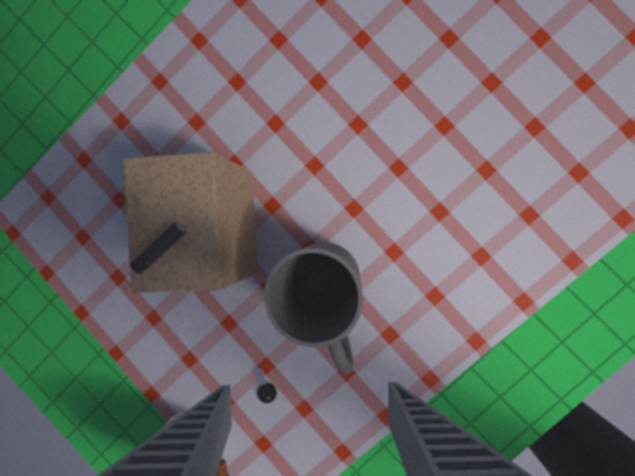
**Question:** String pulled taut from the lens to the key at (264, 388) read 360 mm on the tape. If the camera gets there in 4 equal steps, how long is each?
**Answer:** 90 mm

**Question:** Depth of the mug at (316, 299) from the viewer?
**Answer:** 351 mm

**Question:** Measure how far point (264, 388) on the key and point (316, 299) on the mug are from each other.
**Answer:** 106 mm

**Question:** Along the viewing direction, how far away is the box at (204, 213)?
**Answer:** 257 mm

